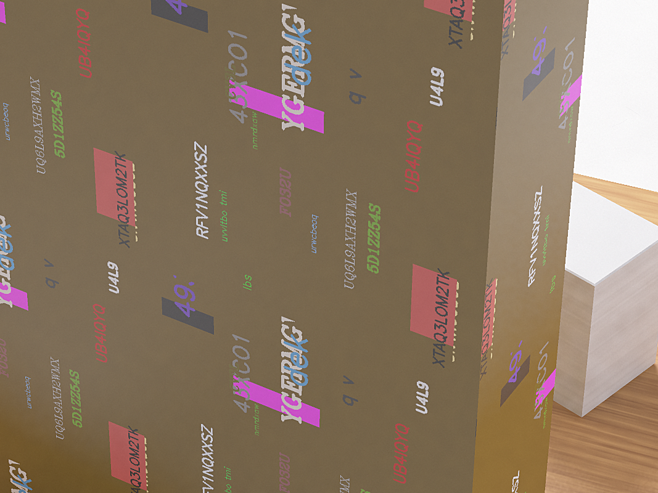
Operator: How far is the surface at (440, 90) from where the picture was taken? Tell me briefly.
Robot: Somewhere near 28 inches.
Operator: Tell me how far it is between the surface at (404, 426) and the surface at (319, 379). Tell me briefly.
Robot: ~1.3 inches
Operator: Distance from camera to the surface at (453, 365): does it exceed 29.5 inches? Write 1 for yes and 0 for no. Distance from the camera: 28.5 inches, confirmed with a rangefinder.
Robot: 0.
